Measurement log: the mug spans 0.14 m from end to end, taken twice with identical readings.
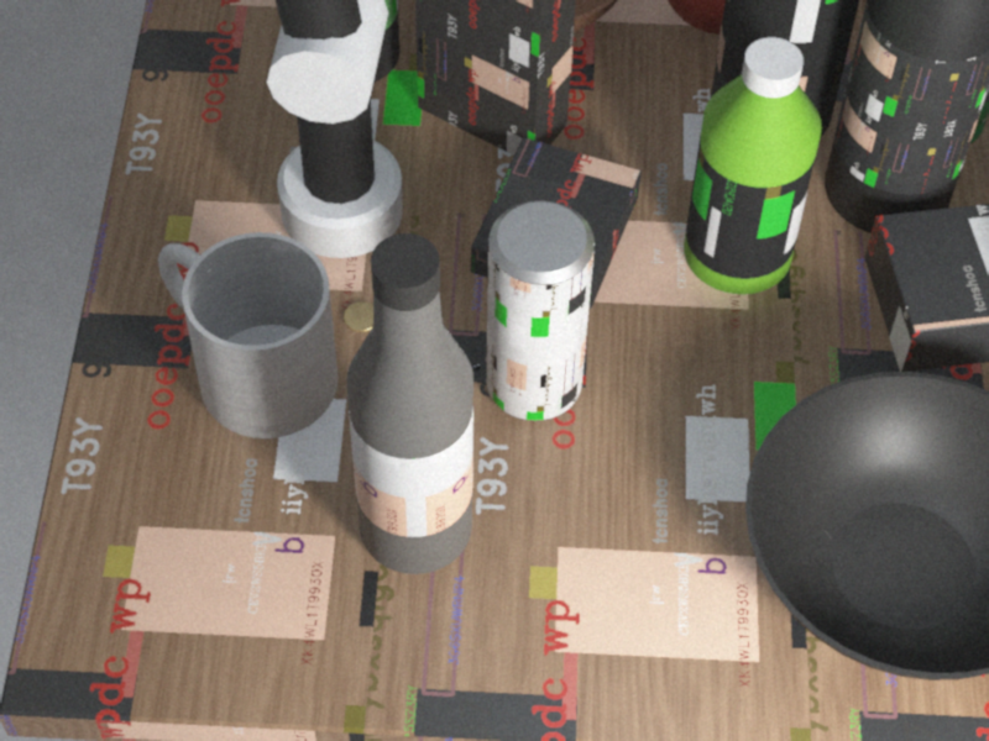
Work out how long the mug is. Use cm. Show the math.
Real span = 14.0 cm (your figure)
There's nothing to calculate: the length is 14.0 cm.
